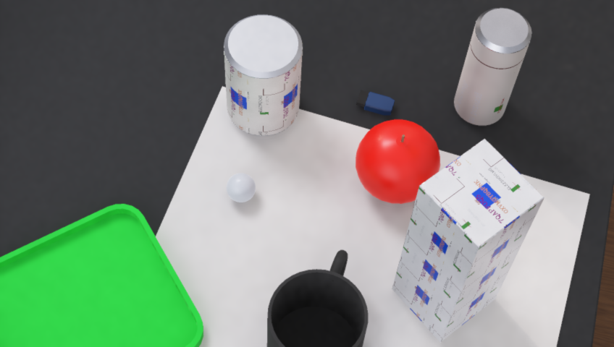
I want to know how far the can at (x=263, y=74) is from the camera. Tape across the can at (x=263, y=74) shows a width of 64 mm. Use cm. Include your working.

Real size = 6.4 cm (as stated)
Opposite edges: (225, 75), (300, 75)
Size in the image = 300 − 225 = 75 px
Focal length ≈ 1070 px
Distance from the camera = focal length × real size ÷ size in the image = 1070 × 6.4 ÷ 75 = 91.3 cm
